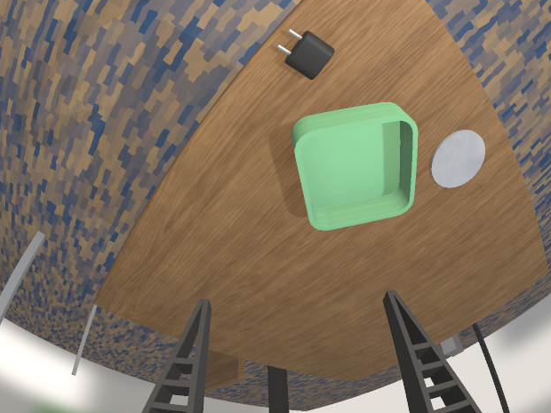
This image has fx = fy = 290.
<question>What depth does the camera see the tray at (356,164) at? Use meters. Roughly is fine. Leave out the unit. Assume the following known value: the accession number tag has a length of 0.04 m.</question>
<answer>0.35</answer>
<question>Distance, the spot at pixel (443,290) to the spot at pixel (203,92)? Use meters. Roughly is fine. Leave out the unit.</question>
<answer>1.08</answer>
